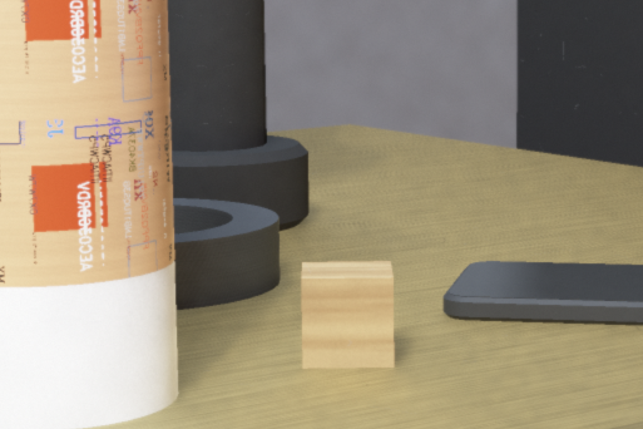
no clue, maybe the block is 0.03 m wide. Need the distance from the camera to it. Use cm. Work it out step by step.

Actual span ~ 2.8 cm
Endpoints: (303, 315), (393, 314)
Span in pixels = sqrt((393 - 303)**2 + (315 - 314)**2) = 90 px
Focal length ~ 2040 px
Distance = focal length * actual span / span in pixels = 2040 * 2.8 / 90 = 63.5 cm
